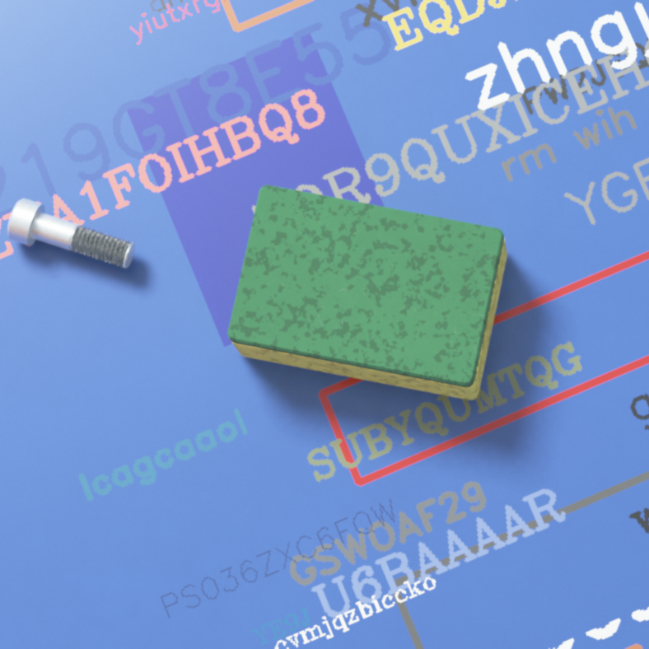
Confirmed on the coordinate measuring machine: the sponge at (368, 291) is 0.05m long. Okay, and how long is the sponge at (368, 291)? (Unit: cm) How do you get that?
Real span = 5.0 cm (your figure)
There's nothing to calculate: the length is 5.0 cm.
